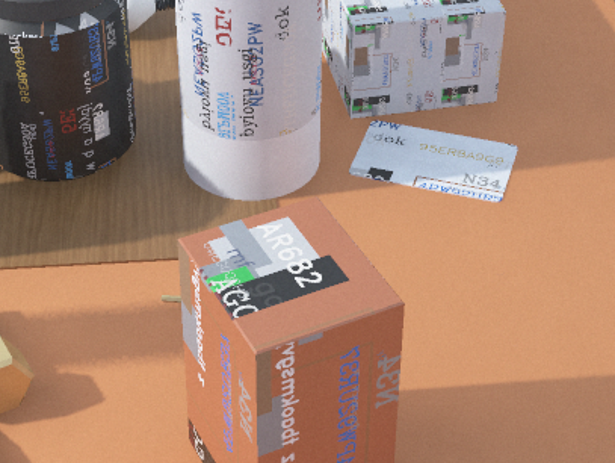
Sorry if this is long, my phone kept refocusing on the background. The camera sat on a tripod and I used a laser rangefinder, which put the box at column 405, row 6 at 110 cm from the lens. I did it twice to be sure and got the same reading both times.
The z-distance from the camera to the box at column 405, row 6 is 110 cm.
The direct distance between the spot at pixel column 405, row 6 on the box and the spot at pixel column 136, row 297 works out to 30.9 cm.
